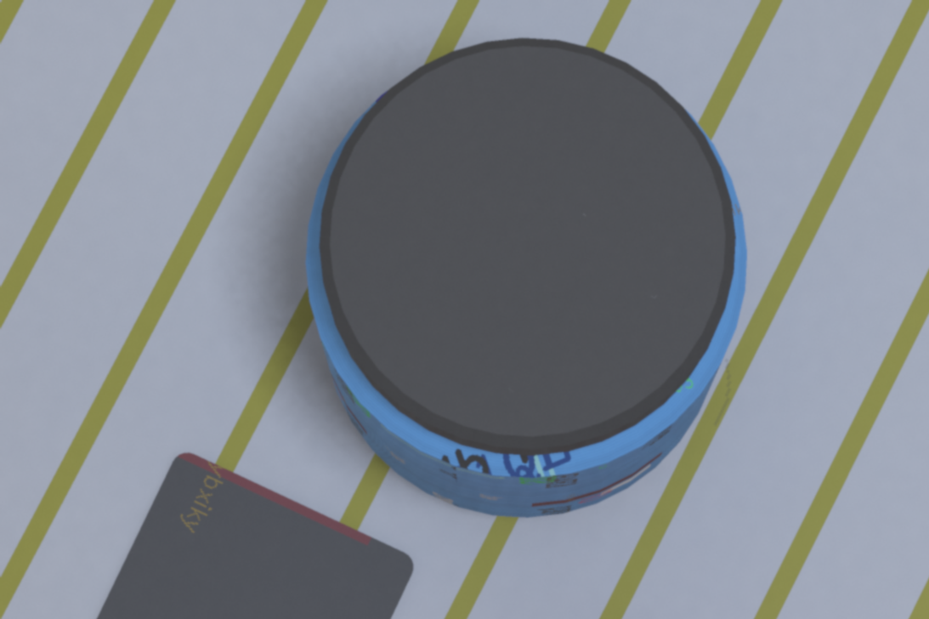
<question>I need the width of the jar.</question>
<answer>about 81 mm</answer>
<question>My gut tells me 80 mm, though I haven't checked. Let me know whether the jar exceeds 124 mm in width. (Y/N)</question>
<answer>N</answer>
